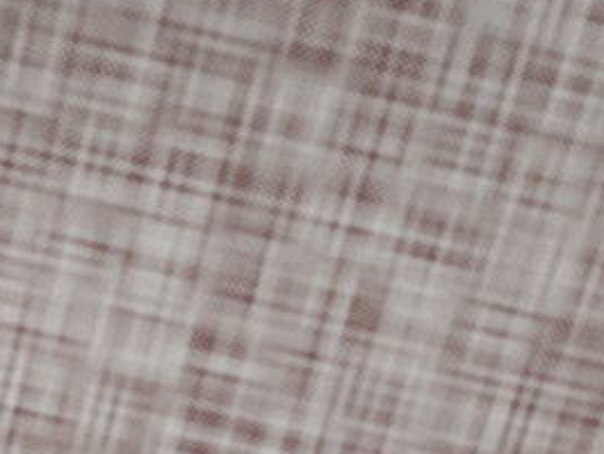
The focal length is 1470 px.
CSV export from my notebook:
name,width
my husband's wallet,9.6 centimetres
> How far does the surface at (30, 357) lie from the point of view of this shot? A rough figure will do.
It's about 34 centimetres away.
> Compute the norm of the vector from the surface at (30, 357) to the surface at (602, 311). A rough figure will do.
Around 13 centimetres, point to point.
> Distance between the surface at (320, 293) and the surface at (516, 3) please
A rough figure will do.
Roughly 8 centimetres.
